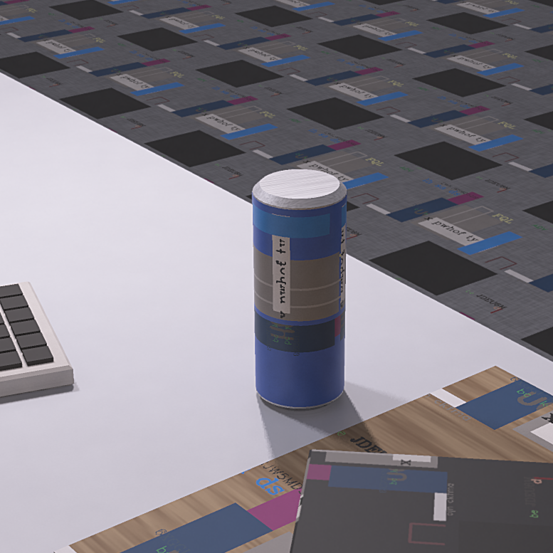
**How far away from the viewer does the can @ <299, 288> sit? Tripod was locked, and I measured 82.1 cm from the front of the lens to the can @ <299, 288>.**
82.1 cm

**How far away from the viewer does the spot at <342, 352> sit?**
85.8 cm

